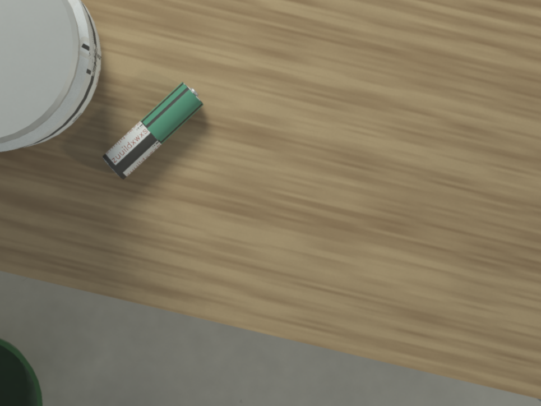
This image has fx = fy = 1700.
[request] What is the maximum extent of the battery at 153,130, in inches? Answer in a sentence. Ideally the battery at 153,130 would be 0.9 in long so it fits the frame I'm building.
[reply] Along its longest axis, the battery at 153,130 measures 2 in.
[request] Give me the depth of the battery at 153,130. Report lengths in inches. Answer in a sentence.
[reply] The distance between the lens and the battery at 153,130 is 29.8 in.
